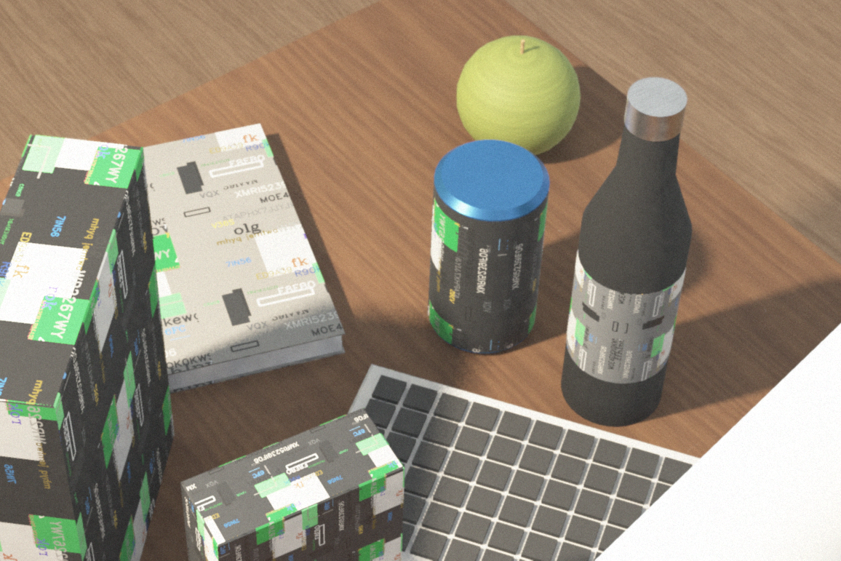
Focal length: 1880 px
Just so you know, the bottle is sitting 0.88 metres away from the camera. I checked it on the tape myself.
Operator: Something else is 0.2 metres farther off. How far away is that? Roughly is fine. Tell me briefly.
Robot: It works out to 1.08 metres.
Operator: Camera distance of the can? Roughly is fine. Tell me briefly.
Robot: The camera is separated from the can by 0.93 metres.
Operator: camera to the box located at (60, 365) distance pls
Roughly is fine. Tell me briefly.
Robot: Measured from the camera, the box located at (60, 365) is 0.73 metres away.
